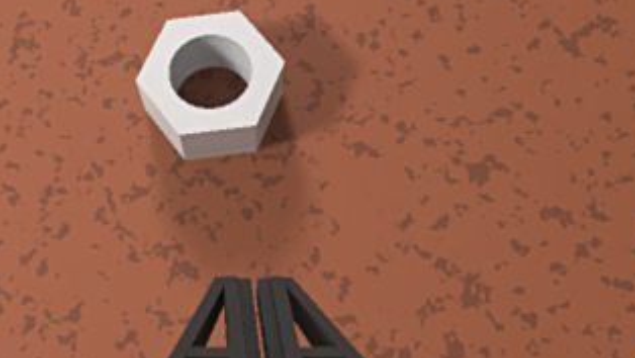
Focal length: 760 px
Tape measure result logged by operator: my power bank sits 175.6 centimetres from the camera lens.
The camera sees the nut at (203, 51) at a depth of 23.6 centimetres.
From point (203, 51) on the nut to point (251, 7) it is 2.9 centimetres.
